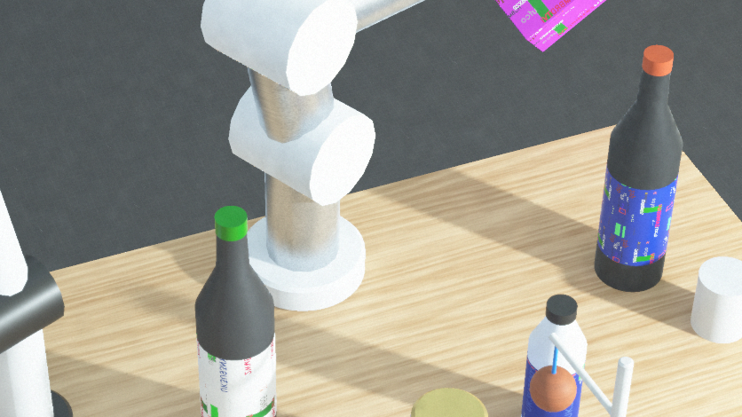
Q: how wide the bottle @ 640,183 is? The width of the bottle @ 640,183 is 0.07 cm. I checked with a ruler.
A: 0.07 cm can't be right. It looks like about 0.07 meters.
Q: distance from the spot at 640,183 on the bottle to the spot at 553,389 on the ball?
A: 0.35 meters.
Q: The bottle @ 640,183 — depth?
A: 1.99 meters.
